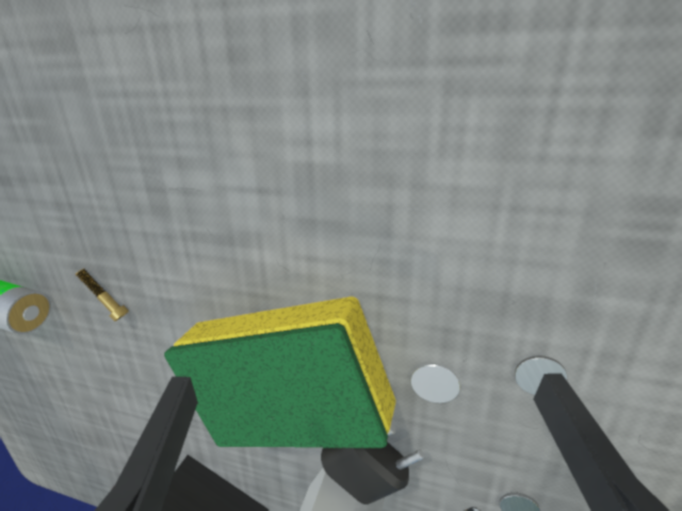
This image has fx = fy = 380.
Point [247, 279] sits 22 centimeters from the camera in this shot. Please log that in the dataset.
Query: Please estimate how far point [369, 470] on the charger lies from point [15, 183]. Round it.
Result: About 28 centimeters
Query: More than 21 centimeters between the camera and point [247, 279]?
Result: Yep
